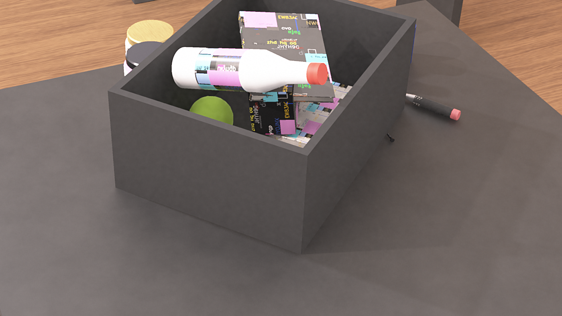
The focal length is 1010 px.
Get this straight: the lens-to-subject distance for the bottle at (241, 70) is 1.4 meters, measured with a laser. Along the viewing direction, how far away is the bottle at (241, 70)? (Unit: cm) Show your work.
Distance ≈ 140.0 cm (given)
So the depth is 140.0 cm.
